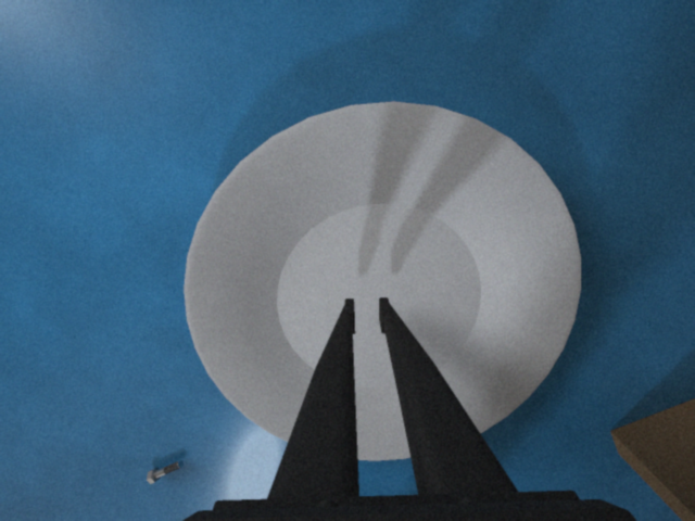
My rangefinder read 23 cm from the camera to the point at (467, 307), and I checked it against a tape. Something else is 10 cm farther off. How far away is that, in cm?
33 cm
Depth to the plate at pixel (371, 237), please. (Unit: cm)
approximately 21 cm
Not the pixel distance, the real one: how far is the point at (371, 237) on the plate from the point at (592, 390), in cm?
approximately 25.7 cm
